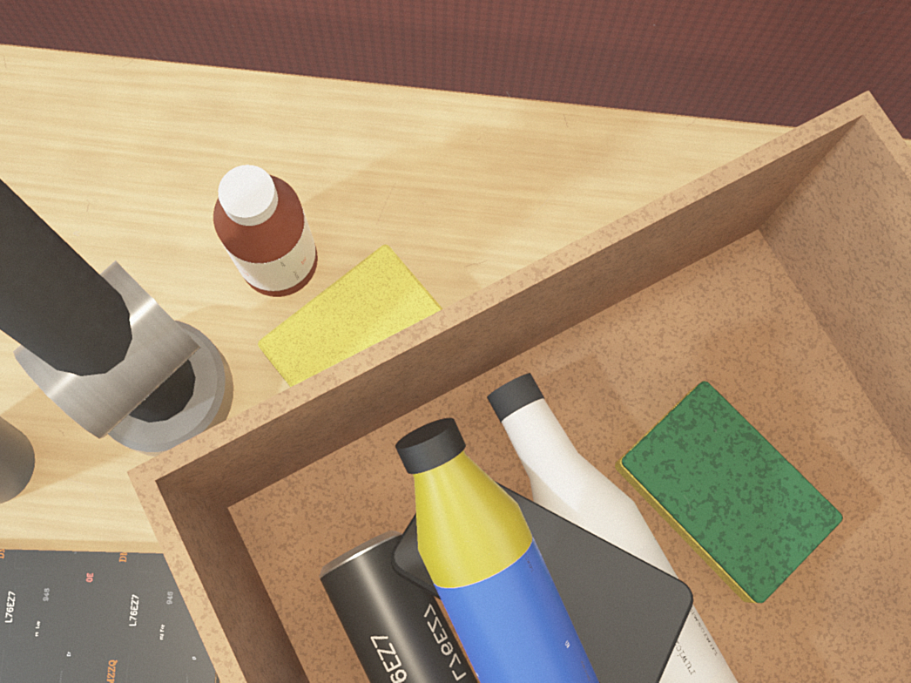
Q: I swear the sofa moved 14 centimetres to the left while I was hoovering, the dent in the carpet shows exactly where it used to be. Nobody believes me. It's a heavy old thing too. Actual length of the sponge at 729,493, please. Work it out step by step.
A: Distance ≈ 58.7 cm
Edge pixels: (657, 423), (799, 564)
Apparent span = √((799 - 657)² + (564 - 423)²) = 200 px
Focal length ≈ 1010 px
Physical span = distance · apparent span / focal length = 58.7 · 200 / 1010 = 11.6 cm
